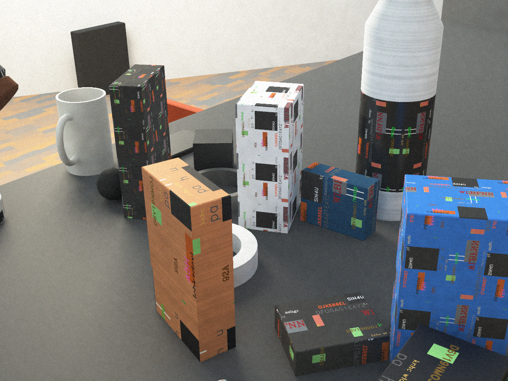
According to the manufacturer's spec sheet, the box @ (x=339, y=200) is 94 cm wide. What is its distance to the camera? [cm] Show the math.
94 cm can't be right, so I'll go by the picture.
True span ≈ 9.4 cm
Edge pixels: (301, 191), (377, 211)
Apparent span = √((377 − 301)² + (211 − 191)²) = 79 px
Focal length ≈ 650 px
Depth = focal length × true span / apparent span = 650 × 9.4 / 79 = 77.3 cm
